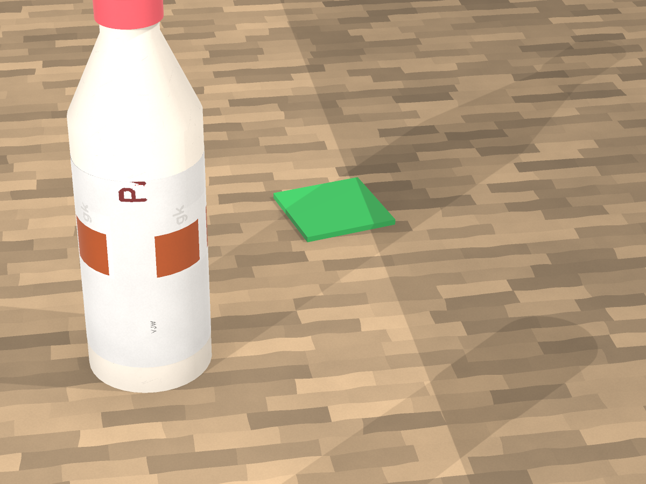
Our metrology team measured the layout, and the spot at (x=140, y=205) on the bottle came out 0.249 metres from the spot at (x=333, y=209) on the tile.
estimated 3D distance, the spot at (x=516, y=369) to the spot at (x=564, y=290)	0.091 metres
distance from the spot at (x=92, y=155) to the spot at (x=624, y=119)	0.505 metres
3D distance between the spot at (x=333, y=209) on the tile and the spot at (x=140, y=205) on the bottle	0.249 metres
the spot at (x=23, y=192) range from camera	0.976 metres
